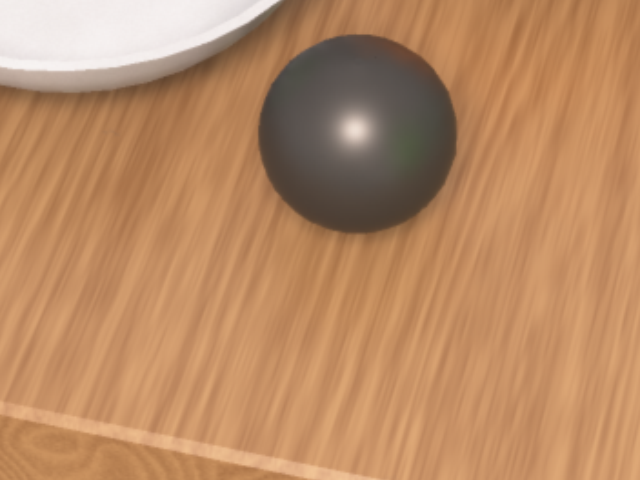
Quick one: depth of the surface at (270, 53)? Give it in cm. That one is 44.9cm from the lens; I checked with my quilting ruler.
44.9cm

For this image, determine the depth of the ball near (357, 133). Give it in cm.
about 39.8cm

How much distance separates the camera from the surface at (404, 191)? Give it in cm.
about 40.3cm

